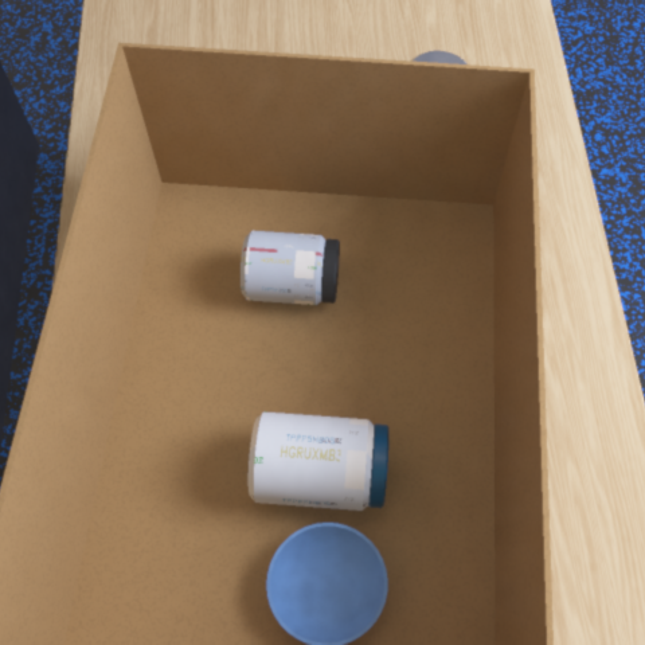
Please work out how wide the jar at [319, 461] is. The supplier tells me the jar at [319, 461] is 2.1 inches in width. 2.1 inches.
